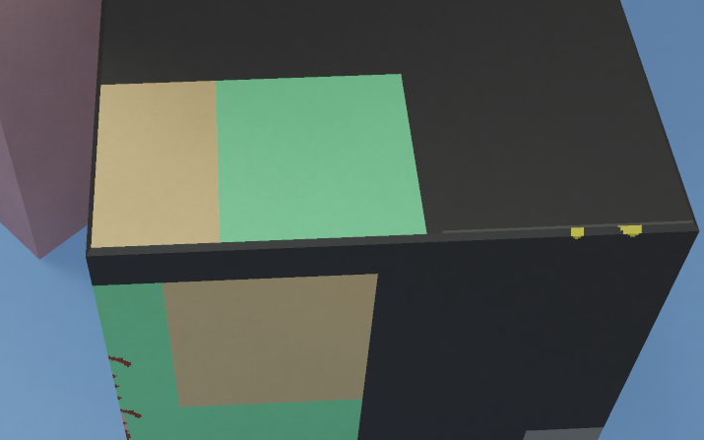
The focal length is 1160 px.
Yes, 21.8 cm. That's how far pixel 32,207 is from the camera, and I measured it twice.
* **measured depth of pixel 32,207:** 21.8 cm.
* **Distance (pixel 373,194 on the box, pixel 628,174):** 3.6 cm.
